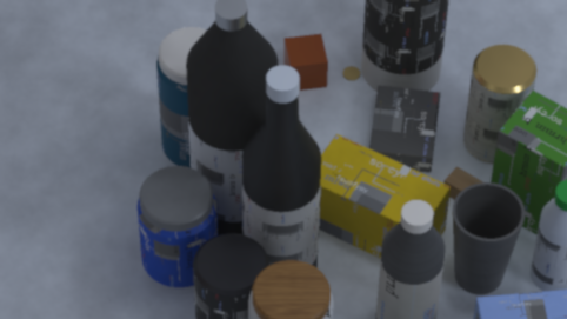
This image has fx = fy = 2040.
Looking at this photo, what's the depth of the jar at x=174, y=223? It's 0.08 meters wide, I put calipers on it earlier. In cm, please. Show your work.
Actual span = 8.0 cm (as stated)
Opposite edges: (139, 226), (217, 226)
Apparent span = 217 - 139 = 78 px
Distance from the camera = focal length * actual span / apparent span = 2040 * 8.0 / 78 = 209.2 cm
